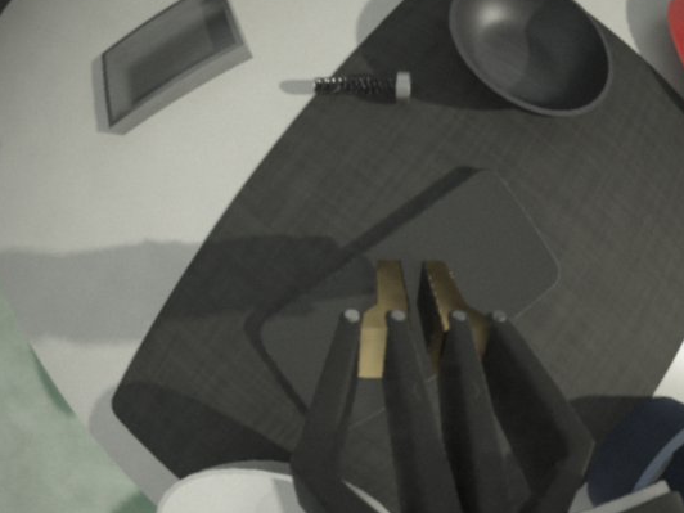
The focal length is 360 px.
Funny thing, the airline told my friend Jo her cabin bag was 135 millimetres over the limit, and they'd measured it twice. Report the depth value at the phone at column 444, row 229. 178 millimetres
